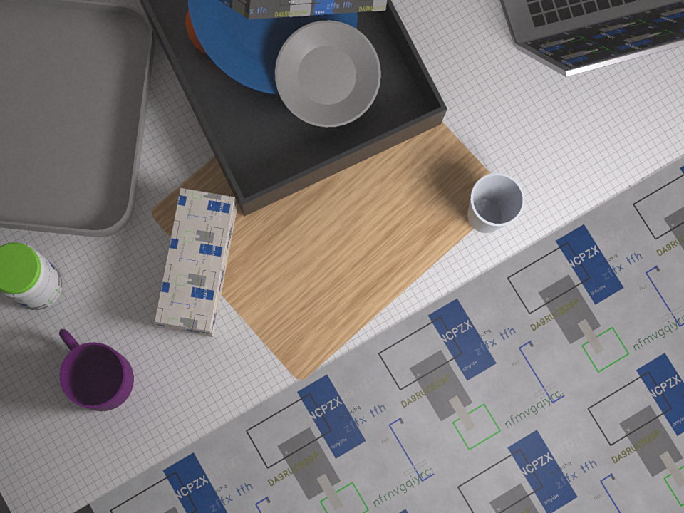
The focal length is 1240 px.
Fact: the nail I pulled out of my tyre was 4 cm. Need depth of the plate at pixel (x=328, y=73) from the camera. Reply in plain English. Its depth is about 166 cm.
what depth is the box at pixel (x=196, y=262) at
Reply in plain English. Around 159 cm.
